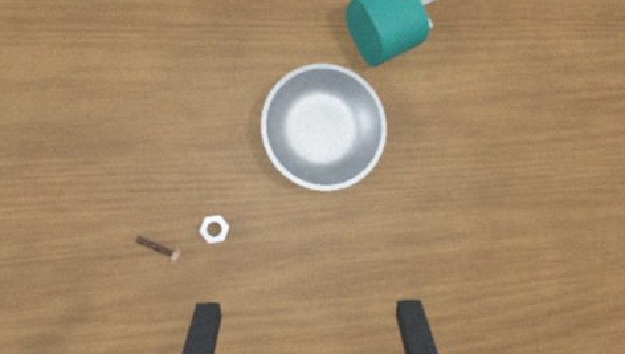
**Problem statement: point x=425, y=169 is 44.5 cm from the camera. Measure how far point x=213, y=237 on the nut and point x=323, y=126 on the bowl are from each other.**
13.7 cm.

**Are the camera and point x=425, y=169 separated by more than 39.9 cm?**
Yes.

